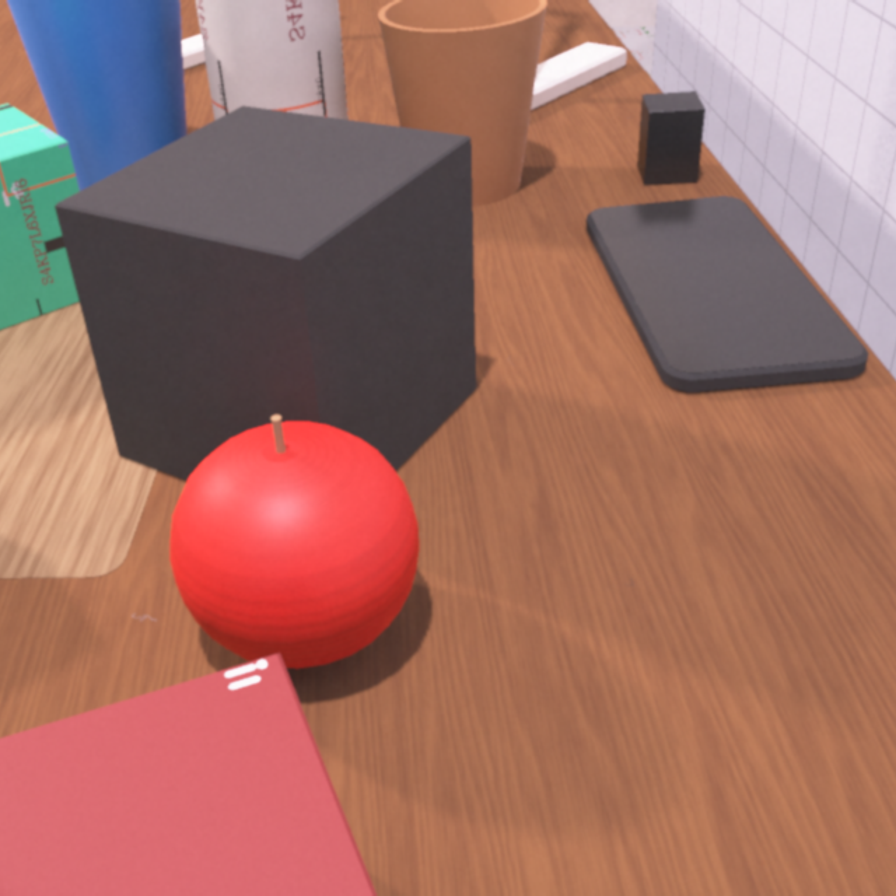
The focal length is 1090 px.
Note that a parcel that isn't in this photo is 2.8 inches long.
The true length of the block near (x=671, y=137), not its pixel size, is 1.7 inches.
